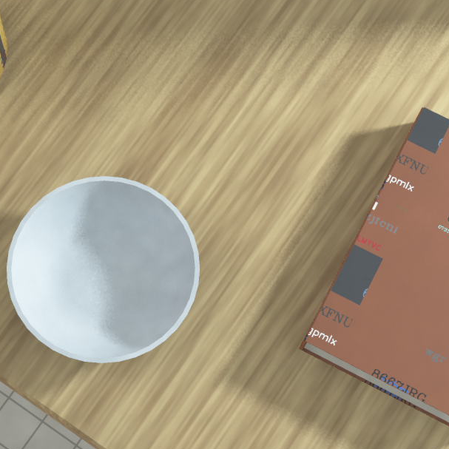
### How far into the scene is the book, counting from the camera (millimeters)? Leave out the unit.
785

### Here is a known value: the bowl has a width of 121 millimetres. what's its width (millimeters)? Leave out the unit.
121

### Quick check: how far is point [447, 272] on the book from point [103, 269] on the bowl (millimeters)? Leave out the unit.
222

